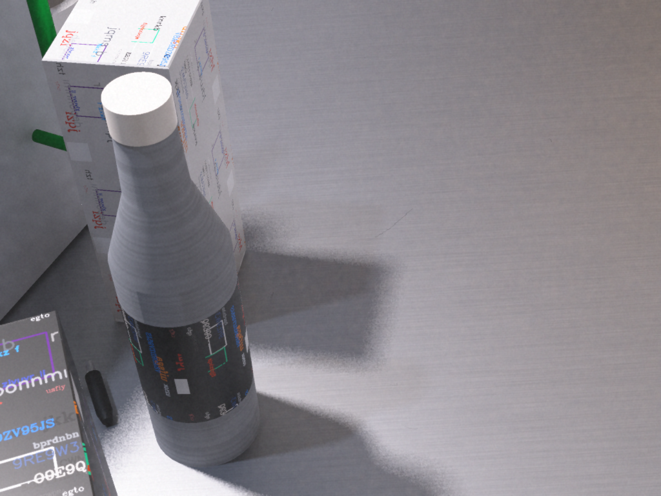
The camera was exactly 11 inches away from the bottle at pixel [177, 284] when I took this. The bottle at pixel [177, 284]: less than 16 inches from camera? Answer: yep
